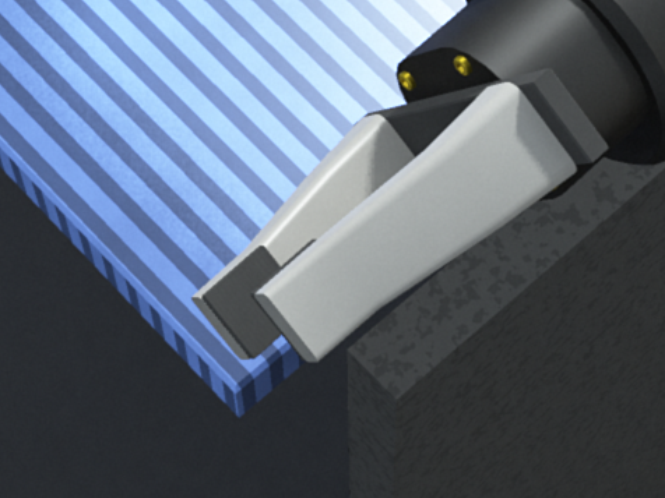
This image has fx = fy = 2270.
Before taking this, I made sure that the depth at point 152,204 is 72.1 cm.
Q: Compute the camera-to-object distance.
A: 72.1 cm.
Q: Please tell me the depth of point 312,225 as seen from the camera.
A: ~46.8 cm.
